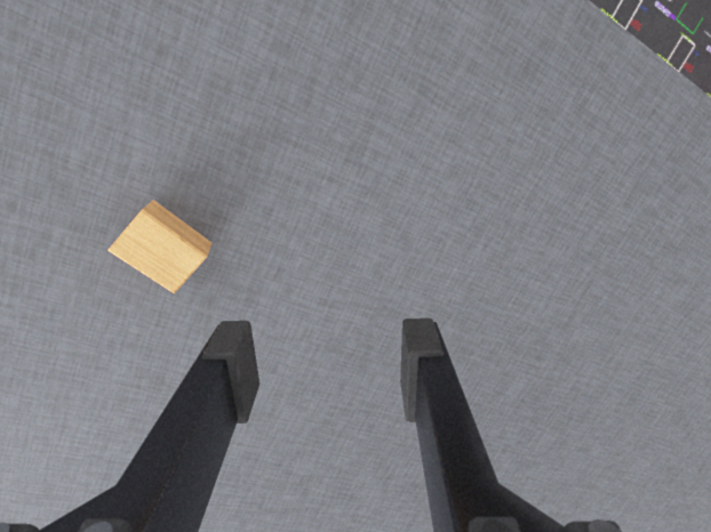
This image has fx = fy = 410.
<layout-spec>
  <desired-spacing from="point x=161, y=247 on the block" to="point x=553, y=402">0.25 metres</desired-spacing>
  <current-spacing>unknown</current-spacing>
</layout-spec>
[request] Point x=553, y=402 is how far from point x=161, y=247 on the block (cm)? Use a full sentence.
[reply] In the real scene, point x=161, y=247 on the block and point x=553, y=402 are separated by 22.4 cm, point to point.
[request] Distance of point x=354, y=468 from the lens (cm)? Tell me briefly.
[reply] Point x=354, y=468 is at a depth of 22.4 cm.
